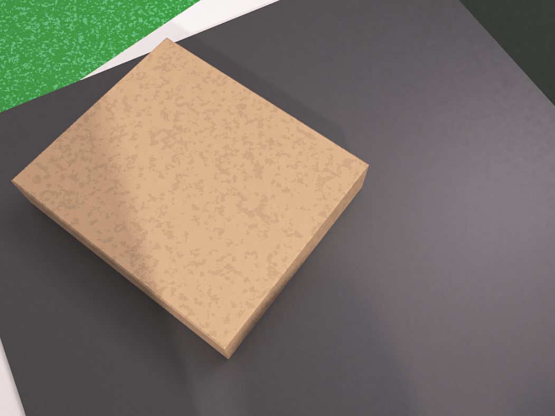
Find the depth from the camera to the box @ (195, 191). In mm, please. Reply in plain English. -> Looks like 268 mm.
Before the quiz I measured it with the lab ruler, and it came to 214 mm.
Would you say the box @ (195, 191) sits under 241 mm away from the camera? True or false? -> True
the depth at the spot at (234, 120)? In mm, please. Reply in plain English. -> The depth is 228 mm.
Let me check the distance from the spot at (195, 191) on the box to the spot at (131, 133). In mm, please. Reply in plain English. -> I get 38 mm.
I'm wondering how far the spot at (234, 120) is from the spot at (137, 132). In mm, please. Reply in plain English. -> I get 40 mm.
